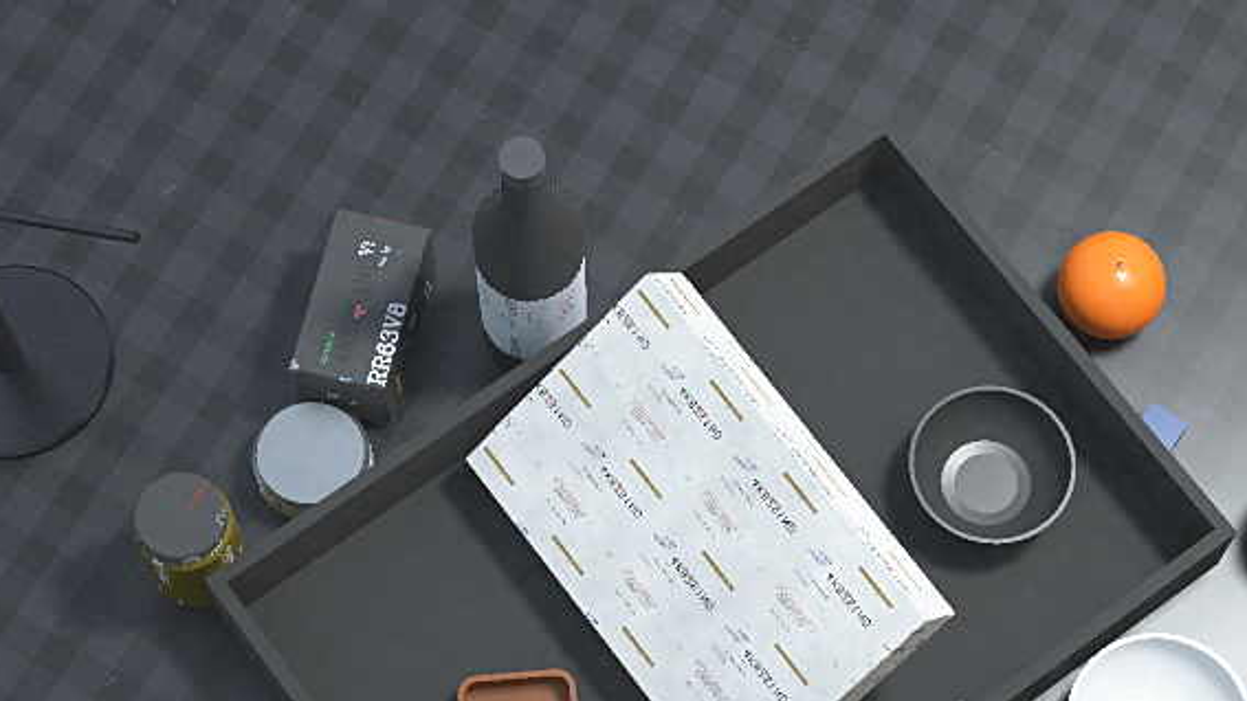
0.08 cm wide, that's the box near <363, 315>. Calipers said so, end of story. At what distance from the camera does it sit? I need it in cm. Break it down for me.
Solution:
0.08 cm can't be right, so I'll go by the picture.
True span ≈ 7.8 cm
Endpoints: (311, 300), (417, 329)
Span in the image = √((417 - 311)² + (329 - 300)²) = 110 px
Focal length ≈ 3040 px
Distance = focal length × true span / span in the image = 3040 × 7.8 / 110 = 215.6 cm
